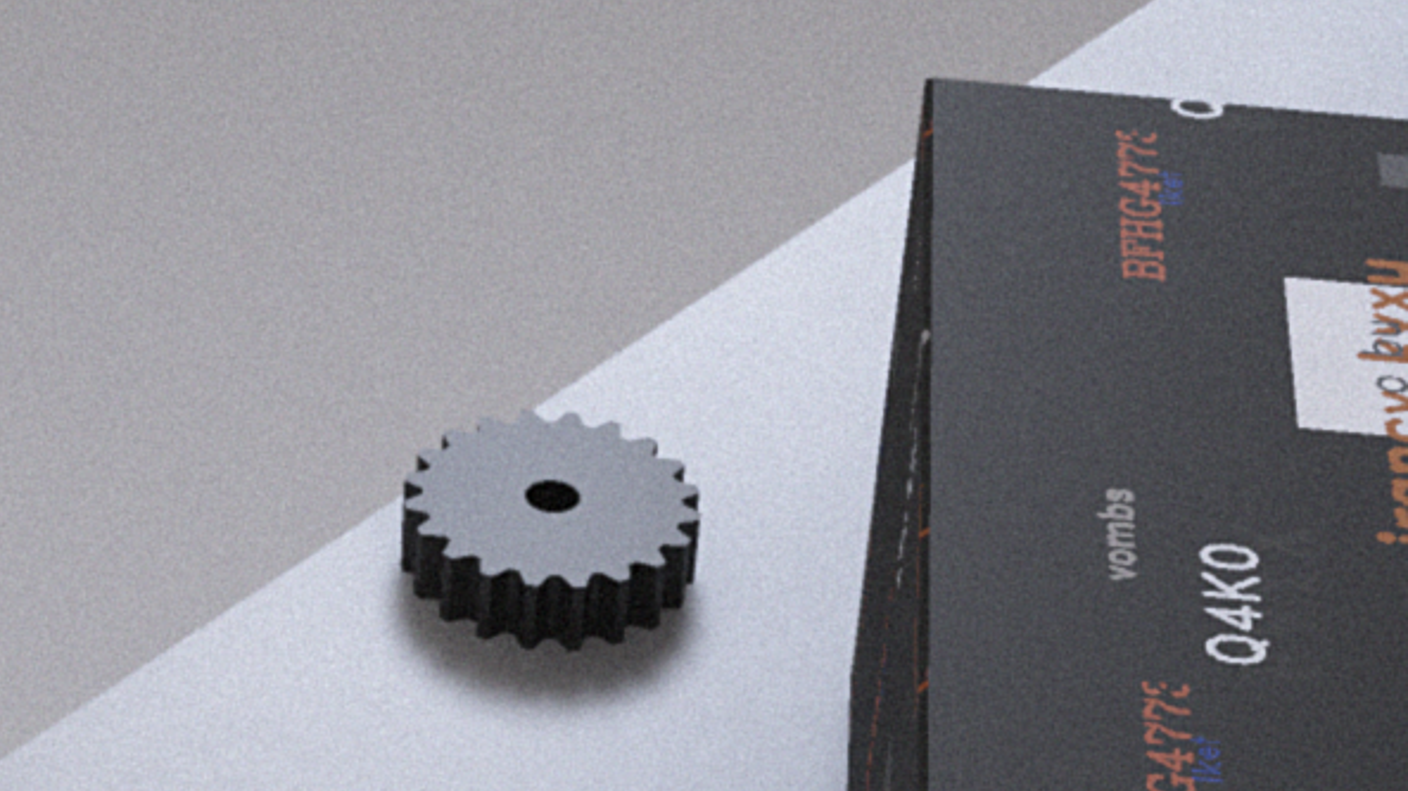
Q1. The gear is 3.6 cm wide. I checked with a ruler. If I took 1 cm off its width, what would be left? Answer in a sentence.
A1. It works out to 2.6 cm.

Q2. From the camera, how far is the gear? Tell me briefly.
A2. Depth: 62.6 cm.

